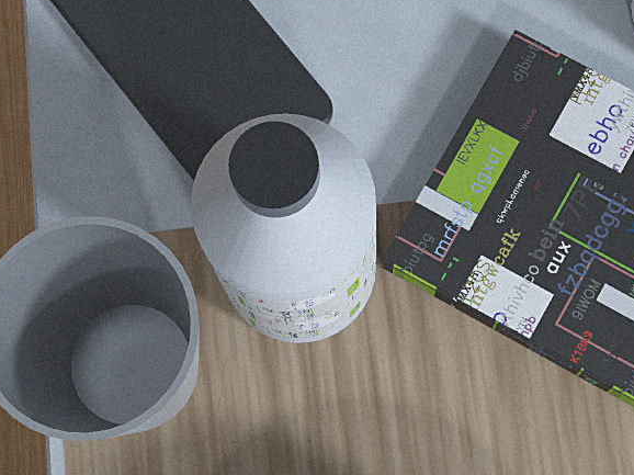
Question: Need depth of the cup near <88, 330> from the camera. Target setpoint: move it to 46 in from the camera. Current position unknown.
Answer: approx. 25.7 in

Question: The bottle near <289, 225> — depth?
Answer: approx. 20.1 in

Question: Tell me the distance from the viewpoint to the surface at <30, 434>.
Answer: approx. 59.7 in

